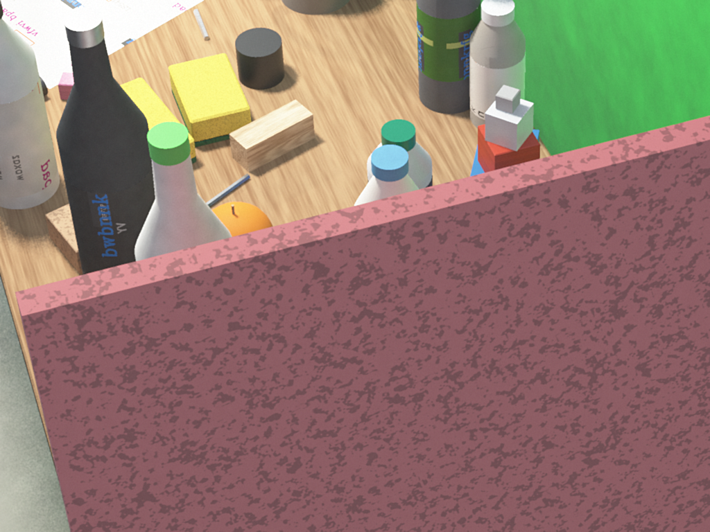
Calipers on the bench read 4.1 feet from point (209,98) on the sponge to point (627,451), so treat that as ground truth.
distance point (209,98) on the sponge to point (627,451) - 4.1 feet
